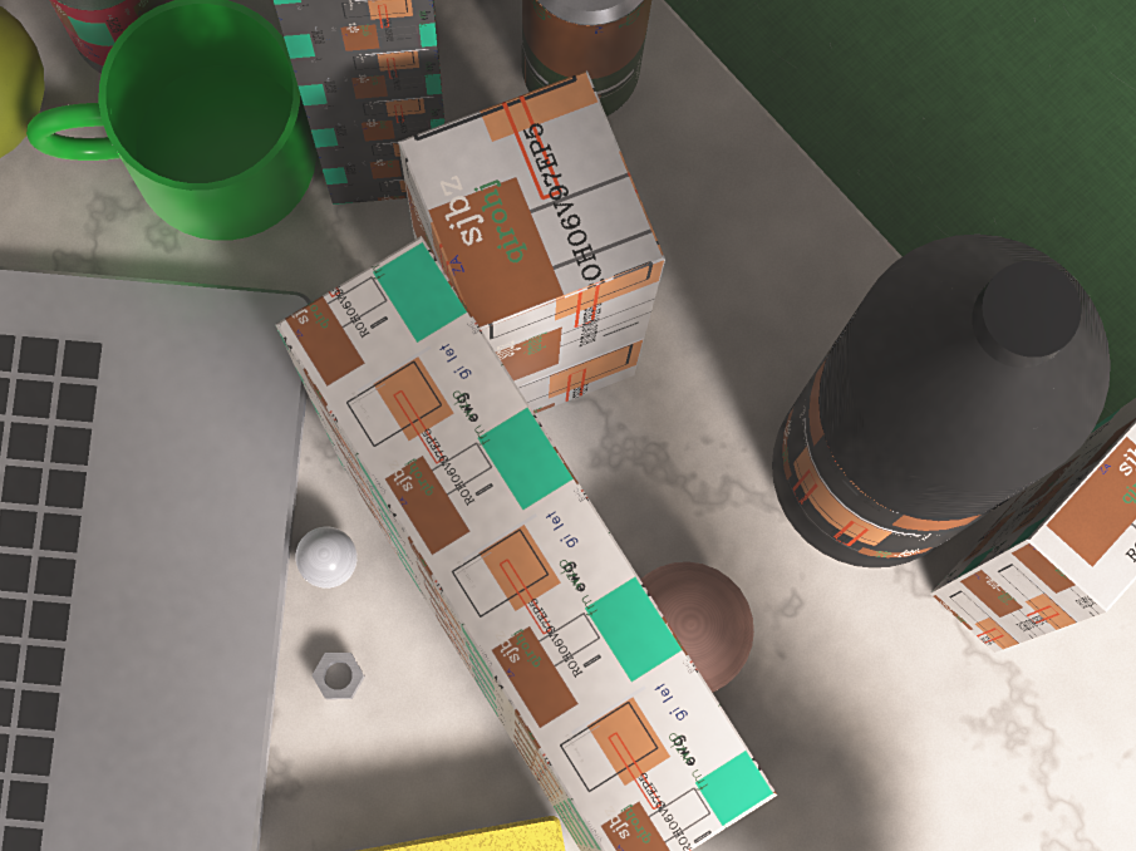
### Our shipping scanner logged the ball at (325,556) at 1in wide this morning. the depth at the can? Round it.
35in.

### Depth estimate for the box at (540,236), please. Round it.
31in.

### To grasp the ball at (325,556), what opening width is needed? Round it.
1in.

